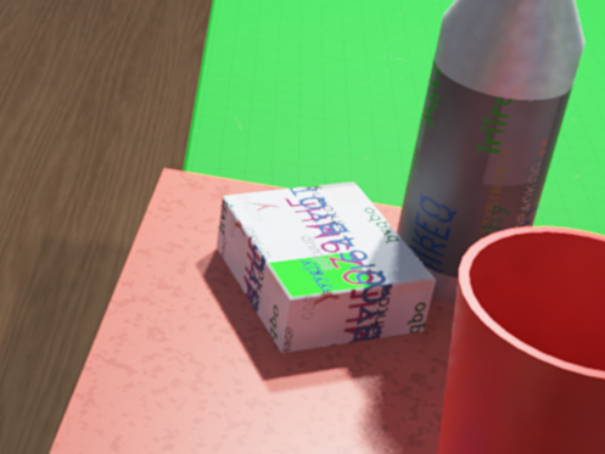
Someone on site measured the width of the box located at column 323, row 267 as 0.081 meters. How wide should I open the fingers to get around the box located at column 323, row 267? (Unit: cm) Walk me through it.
Physical span = 8.1 cm (from the question)
There's nothing to calculate: the width is 8.1 cm.
